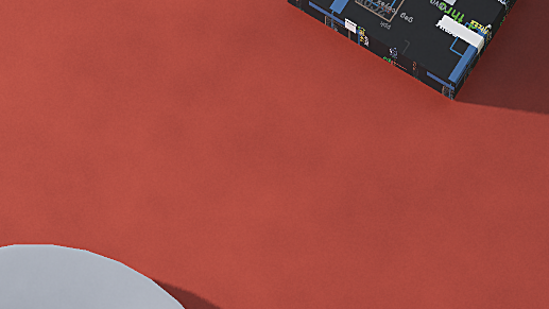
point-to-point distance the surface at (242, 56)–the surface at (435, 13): 0.3 ft
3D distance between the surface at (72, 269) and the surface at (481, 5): 0.7 ft
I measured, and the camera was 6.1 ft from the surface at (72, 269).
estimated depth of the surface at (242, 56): 6.2 ft
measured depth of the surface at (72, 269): 6.1 ft
